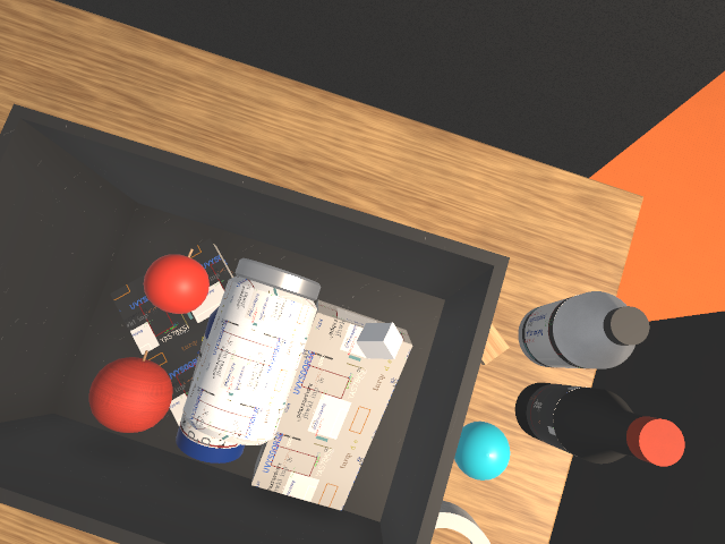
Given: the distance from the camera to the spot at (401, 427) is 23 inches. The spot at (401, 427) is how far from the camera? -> Depth: 23 inches.
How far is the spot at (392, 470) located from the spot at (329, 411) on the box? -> It comes to 4.8 inches.
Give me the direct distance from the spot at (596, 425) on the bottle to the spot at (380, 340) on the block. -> It comes to 7.1 inches.
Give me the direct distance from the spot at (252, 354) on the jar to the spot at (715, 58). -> 21.5 inches
